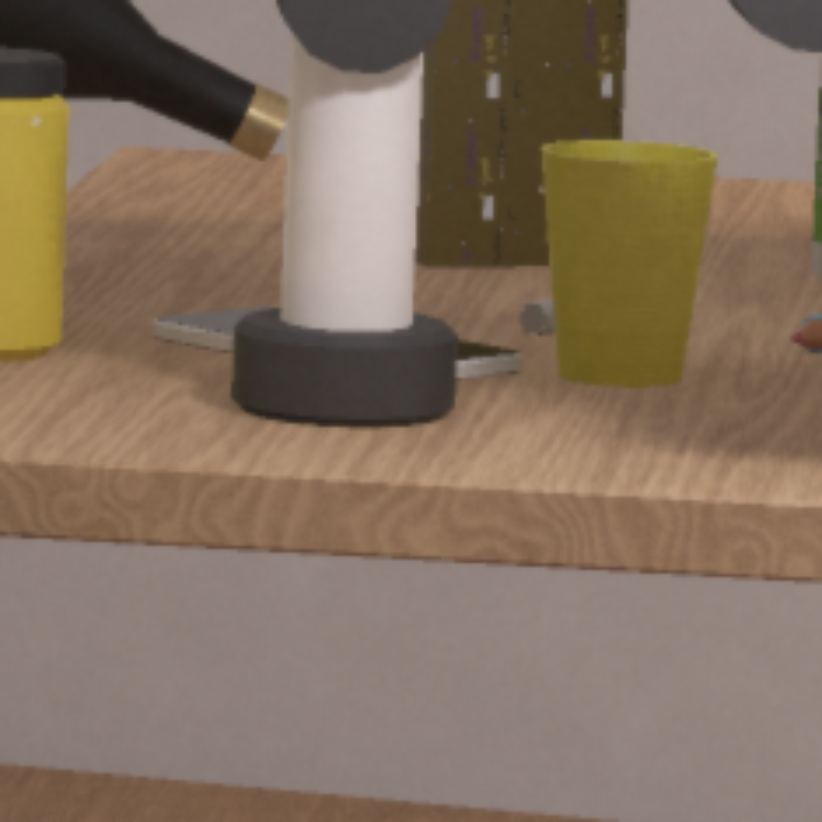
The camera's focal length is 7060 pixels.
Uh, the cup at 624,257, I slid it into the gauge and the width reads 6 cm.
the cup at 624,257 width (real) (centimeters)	6
